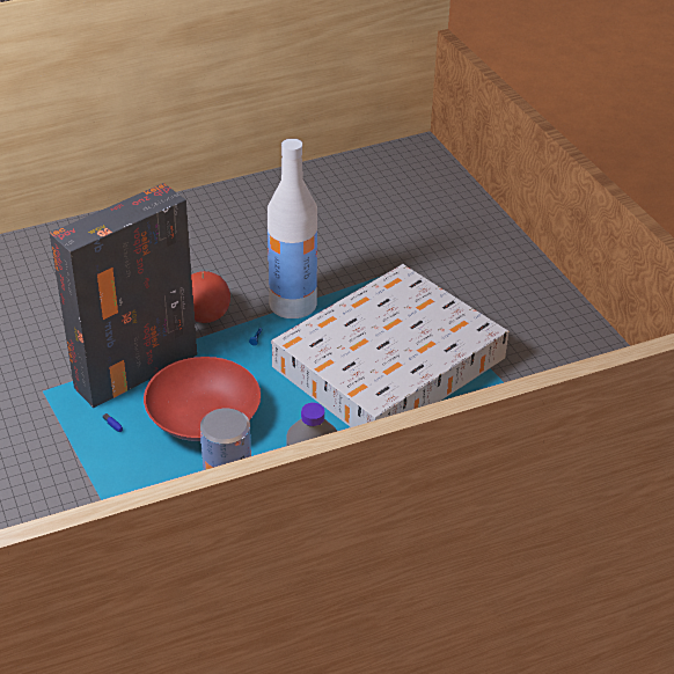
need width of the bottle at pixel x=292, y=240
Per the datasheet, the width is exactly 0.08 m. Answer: 0.08 m
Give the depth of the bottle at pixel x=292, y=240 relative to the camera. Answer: 2.11 m.
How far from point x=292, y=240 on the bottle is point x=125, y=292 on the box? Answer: I get 0.31 m.
